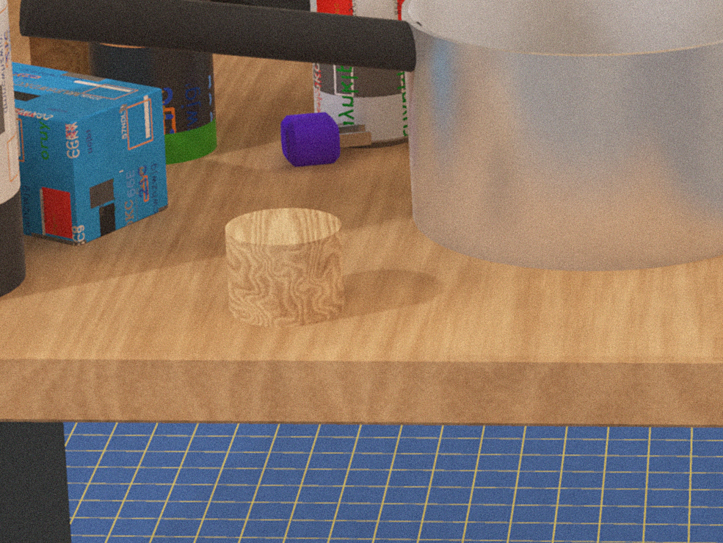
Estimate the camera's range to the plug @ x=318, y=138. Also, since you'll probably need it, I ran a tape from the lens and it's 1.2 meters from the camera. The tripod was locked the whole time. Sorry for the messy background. 1.2 meters
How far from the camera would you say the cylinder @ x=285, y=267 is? 1 meter
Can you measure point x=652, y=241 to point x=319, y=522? 1.6 meters
